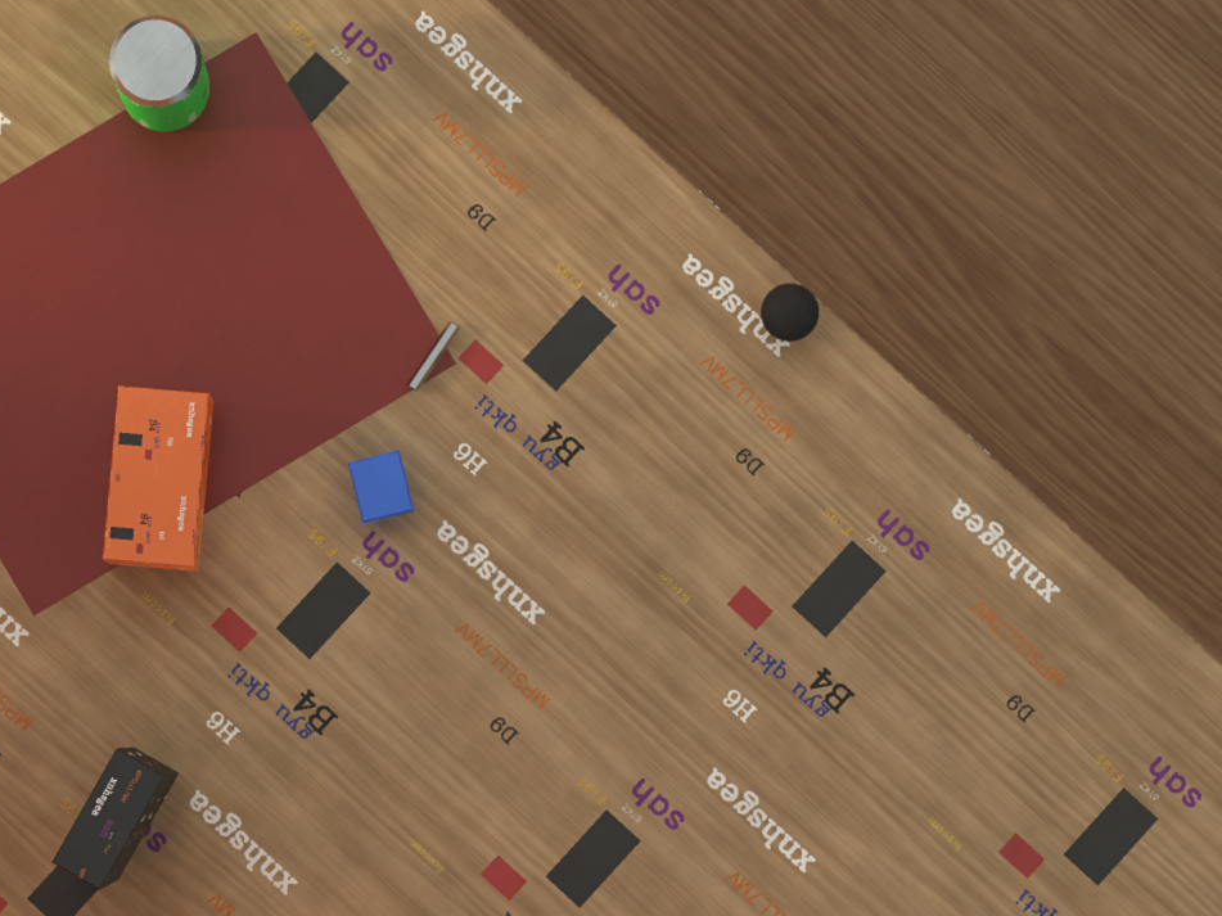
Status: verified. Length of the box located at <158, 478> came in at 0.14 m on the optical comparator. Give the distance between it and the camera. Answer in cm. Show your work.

Physical size ≈ 14.0 cm, as given
Endpoints: (150, 567), (166, 390)
Size in pixels = √((166 - 150)² + (567 - 390)²) = 178 px
Focal length ≈ 3900 px
Distance = focal length × physical size / size in pixels = 3900 × 14.0 / 178 = 306.7 cm
